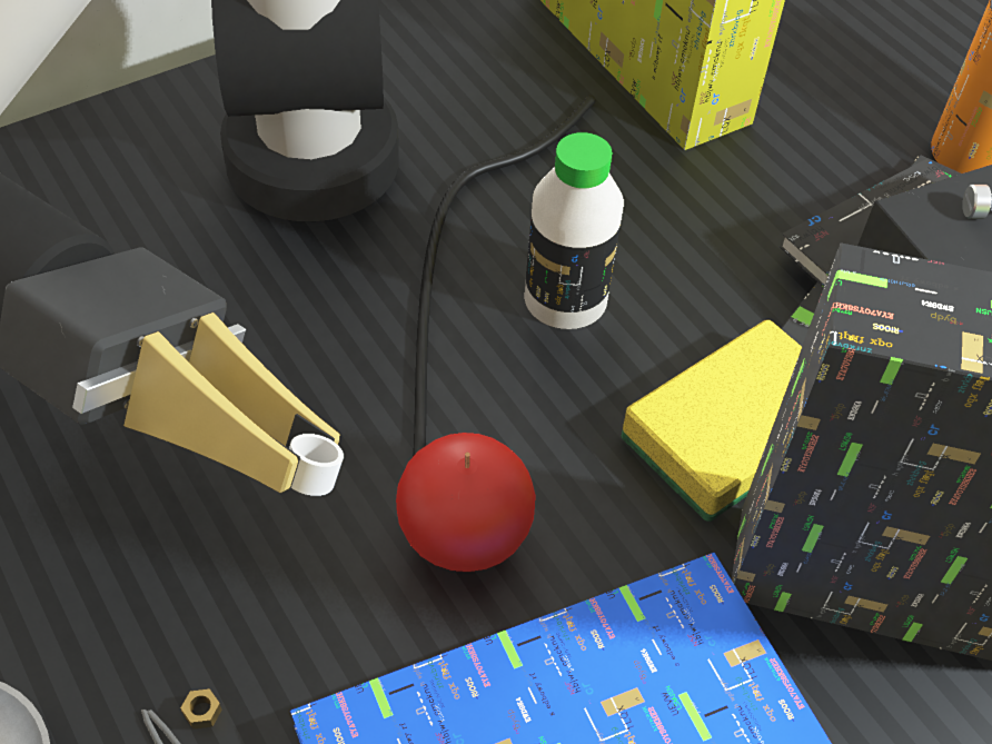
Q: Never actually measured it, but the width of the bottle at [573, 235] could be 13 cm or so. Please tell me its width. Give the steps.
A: Depth ≈ 70.9 cm
Edge pixels: (531, 224), (617, 237)
Size in the image = √((617 − 531)² + (237 − 224)²) = 87 px
Focal length ≈ 1260 px
Real size = depth × size in the image / focal length = 70.9 × 87 / 1260 = 4.9 cm
